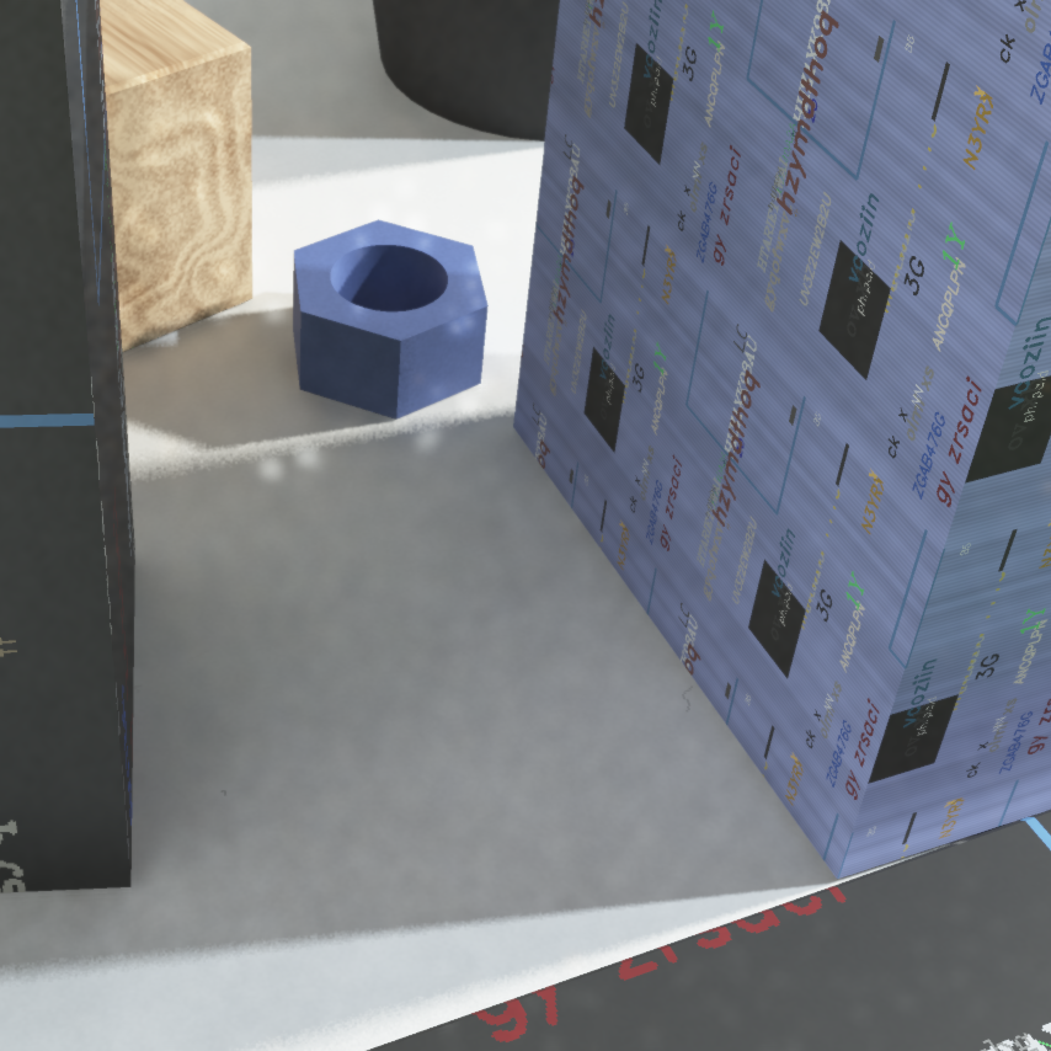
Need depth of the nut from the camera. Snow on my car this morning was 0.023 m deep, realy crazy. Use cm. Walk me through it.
Actual span ≈ 3.3 cm
Edges: (293, 319), (486, 319)
Span in the image = 486 - 293 = 193 px
Focal length ≈ 1890 px
Depth = focal length · actual span / span in the image = 1890 · 3.3 / 193 = 32.3 cm
